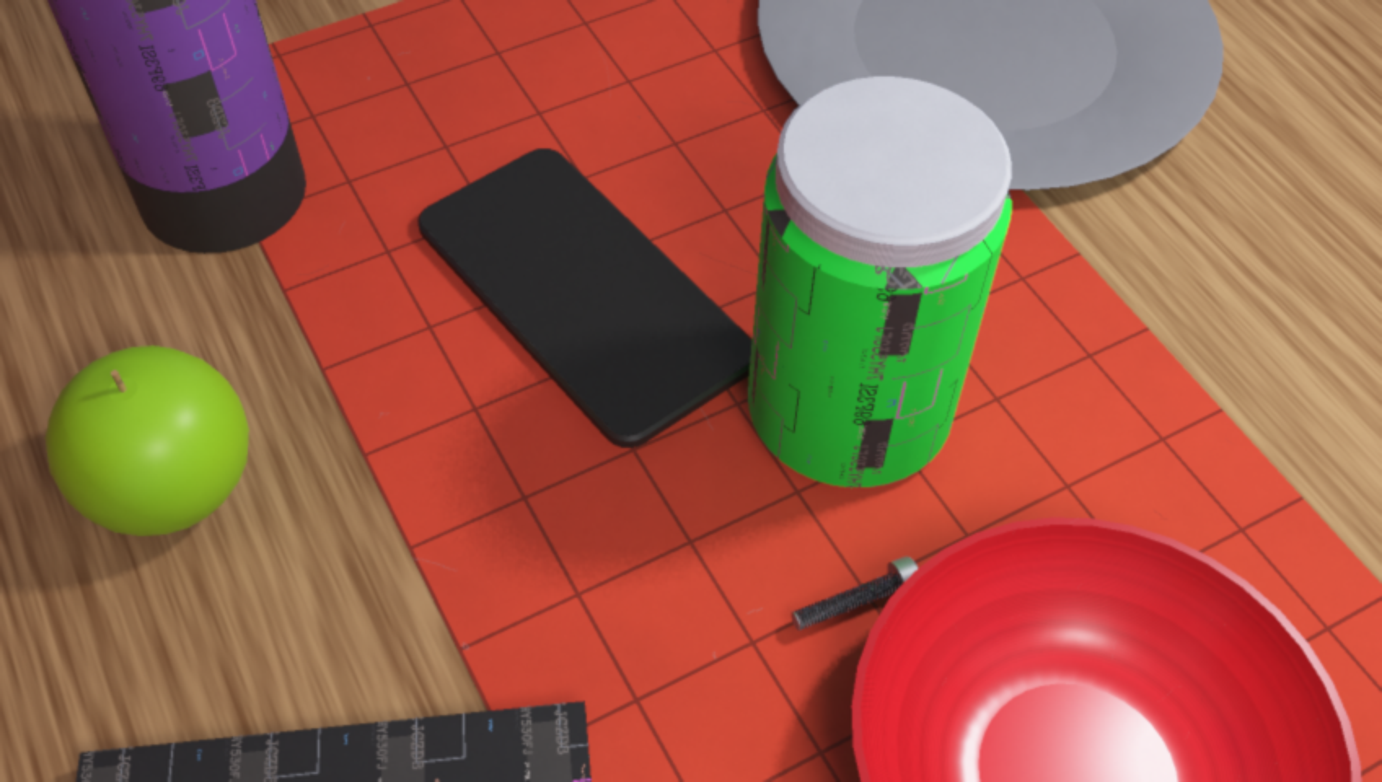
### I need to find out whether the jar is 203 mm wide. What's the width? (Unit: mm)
80

